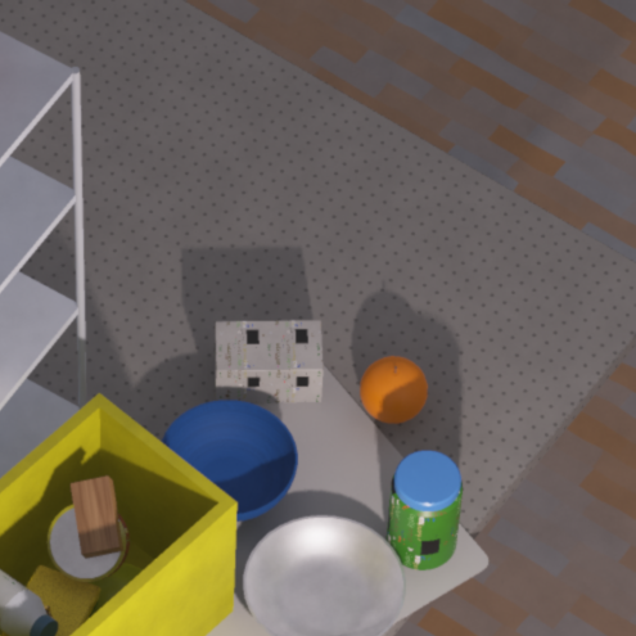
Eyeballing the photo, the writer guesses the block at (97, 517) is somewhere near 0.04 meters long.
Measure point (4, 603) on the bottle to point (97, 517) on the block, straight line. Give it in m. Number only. 0.14
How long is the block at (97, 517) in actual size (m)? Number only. 0.08
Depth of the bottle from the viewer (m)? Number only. 4.36
